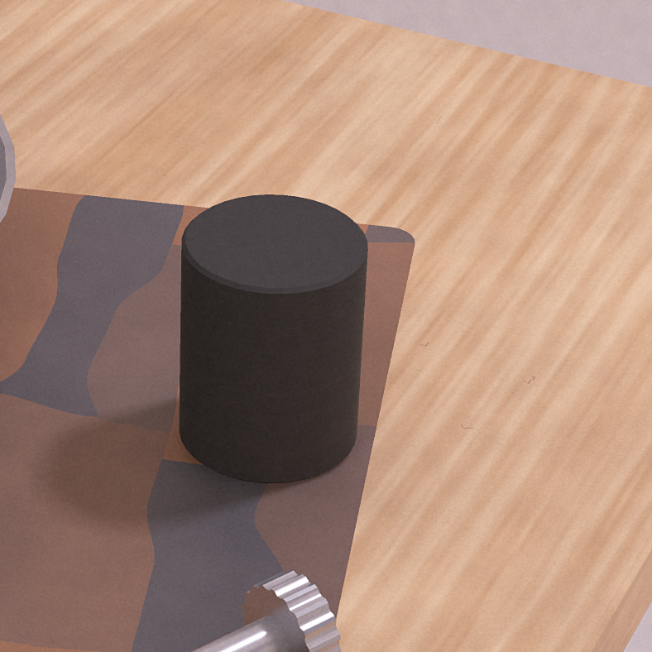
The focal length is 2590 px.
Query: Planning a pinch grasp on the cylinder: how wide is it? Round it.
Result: 5 centimetres.
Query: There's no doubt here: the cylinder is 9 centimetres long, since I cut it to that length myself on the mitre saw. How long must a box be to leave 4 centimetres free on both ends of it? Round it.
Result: 17 centimetres.
